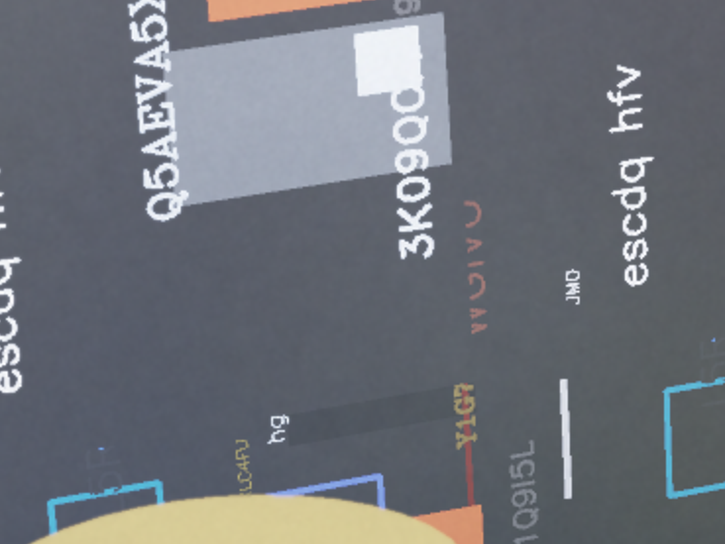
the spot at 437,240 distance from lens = 38 cm
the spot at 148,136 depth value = 37 cm
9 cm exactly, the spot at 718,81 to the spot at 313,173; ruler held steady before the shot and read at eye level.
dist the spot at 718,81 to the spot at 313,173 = 9 cm
